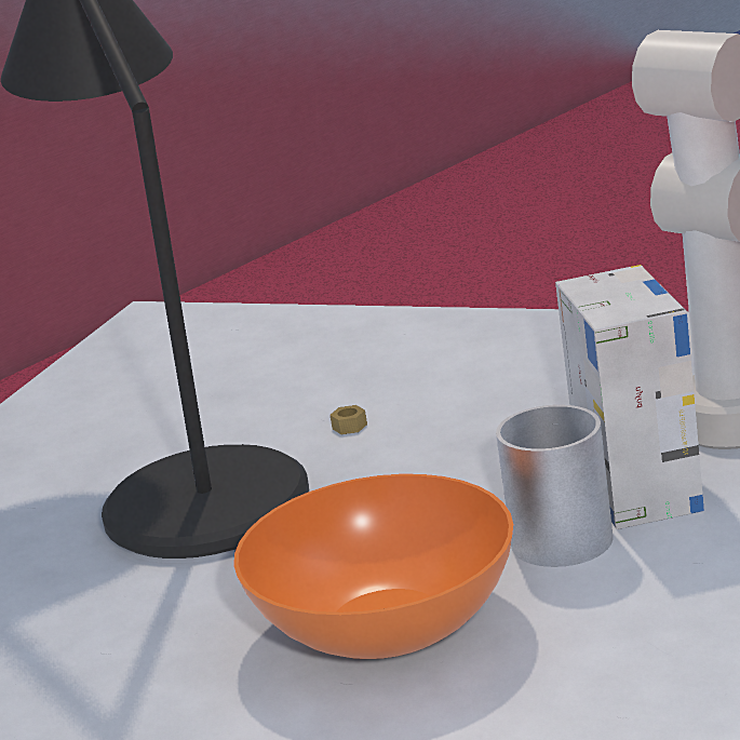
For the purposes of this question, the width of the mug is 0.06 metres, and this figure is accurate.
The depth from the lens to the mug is 1.03 metres.
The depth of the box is 1.05 metres.
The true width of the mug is 0.06 metres.
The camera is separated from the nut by 1.26 metres.
